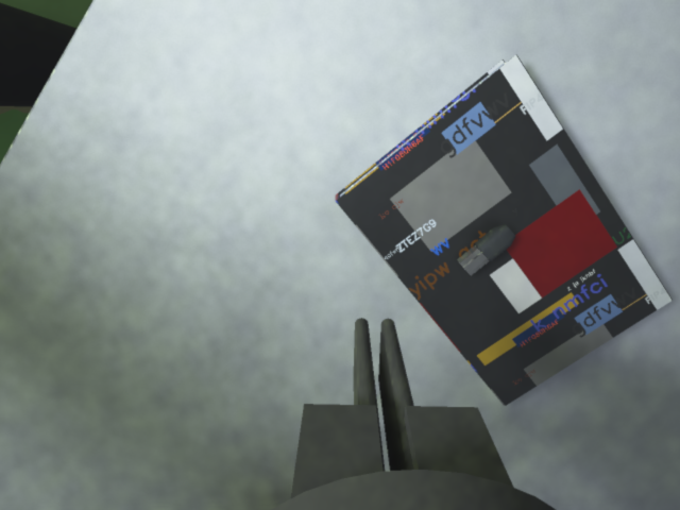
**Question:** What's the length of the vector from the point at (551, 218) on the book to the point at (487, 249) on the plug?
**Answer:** About 49 millimeters

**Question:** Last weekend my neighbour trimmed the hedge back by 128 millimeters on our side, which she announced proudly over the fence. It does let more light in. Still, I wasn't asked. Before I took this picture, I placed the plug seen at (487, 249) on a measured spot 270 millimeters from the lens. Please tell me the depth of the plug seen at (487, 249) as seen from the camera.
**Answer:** 270 millimeters

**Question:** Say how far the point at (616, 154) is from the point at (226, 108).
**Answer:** About 255 millimeters

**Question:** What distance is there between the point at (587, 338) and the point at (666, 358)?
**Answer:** About 86 millimeters

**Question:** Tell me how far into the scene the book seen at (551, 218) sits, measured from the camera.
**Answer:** About 277 millimeters

